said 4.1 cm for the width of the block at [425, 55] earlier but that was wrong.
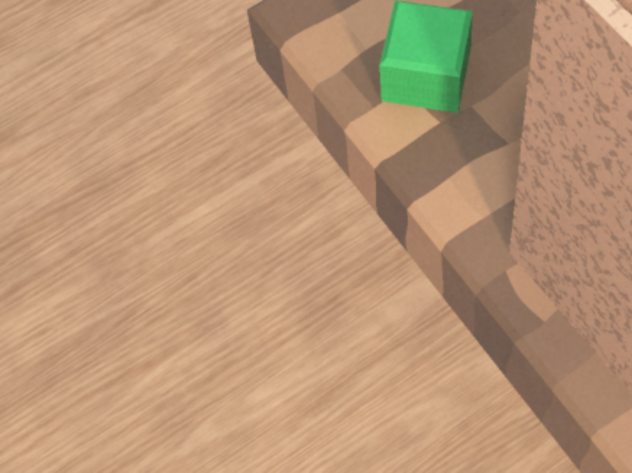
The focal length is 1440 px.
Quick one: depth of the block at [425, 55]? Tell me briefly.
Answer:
Roughly 35.9 cm from the viewpoint.
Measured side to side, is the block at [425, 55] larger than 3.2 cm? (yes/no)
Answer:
no
